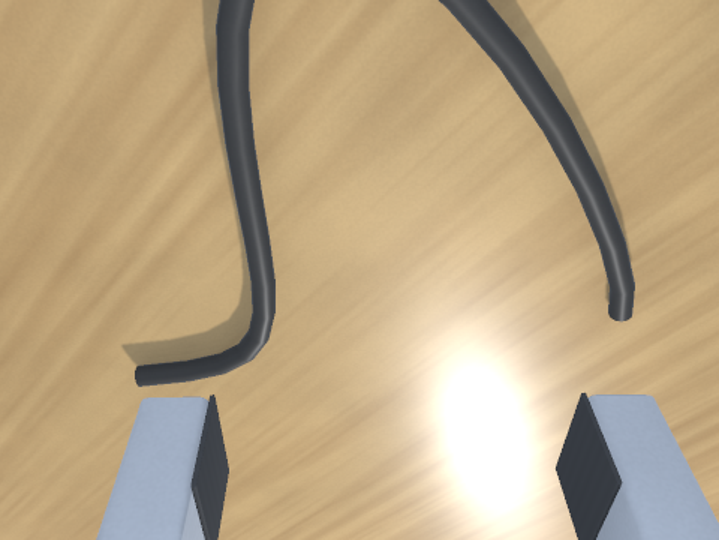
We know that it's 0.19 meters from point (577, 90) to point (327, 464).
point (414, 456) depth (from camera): 0.28 meters.
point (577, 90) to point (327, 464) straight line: 0.19 meters.
